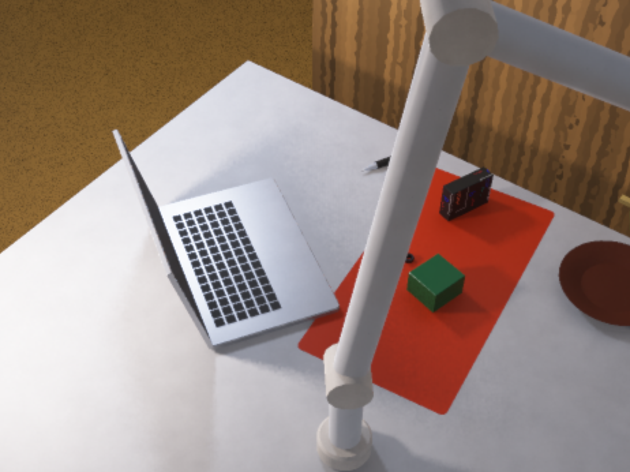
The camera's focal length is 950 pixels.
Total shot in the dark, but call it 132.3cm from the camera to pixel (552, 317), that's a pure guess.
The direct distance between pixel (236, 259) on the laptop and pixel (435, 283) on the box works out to 33.9cm.
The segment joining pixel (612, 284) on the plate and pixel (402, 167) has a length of 77.7cm.
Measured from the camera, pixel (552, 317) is 154.3cm away.
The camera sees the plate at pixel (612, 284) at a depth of 158.6cm.
